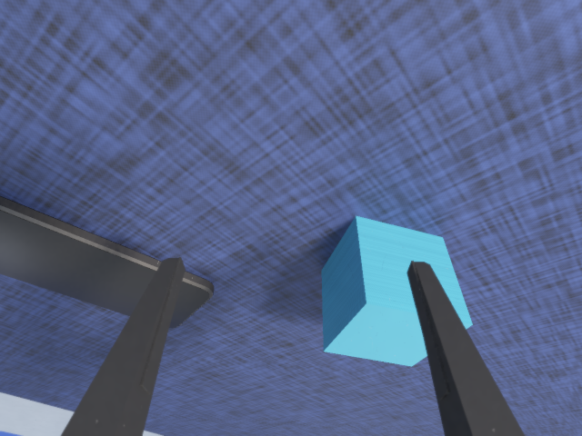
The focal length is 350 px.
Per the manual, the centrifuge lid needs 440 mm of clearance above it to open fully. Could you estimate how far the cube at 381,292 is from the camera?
Around 160 mm.
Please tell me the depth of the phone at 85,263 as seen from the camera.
Around 219 mm.
